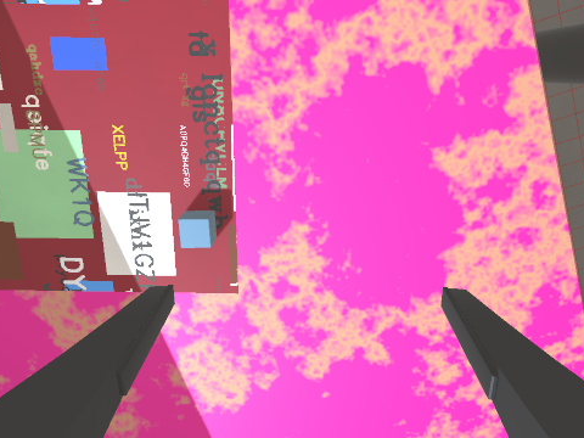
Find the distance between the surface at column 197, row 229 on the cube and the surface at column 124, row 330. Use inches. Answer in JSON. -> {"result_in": 9.6}
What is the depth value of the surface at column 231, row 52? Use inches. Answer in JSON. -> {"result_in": 12.9}
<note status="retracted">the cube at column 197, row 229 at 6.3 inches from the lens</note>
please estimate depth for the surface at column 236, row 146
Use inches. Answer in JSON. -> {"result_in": 13.7}
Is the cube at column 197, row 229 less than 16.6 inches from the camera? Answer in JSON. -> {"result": true}
